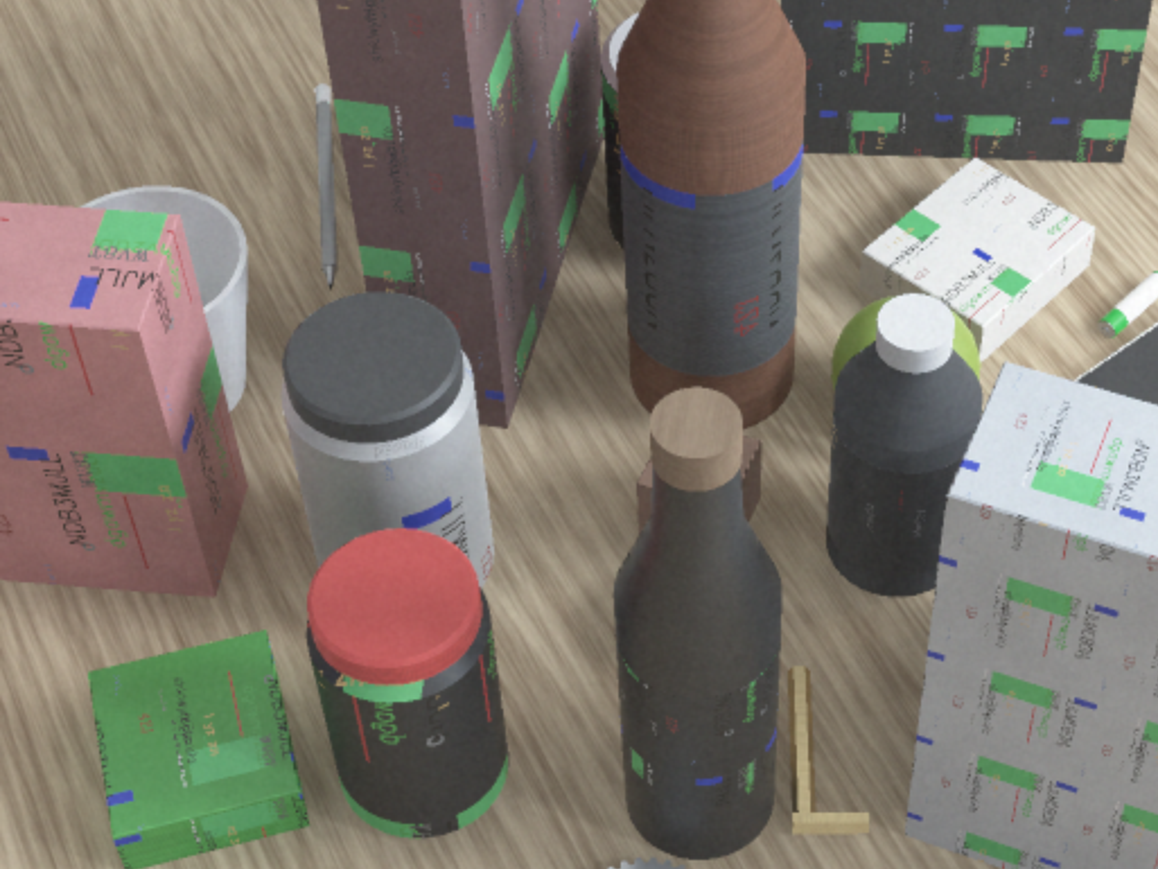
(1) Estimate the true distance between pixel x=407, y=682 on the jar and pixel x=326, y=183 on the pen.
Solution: 385 millimetres
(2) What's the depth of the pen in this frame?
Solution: 1135 millimetres
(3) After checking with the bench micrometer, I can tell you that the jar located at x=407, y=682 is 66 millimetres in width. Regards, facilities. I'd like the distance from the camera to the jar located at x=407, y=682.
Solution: 827 millimetres
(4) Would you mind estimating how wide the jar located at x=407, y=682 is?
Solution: 66 millimetres
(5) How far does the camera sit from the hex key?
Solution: 924 millimetres
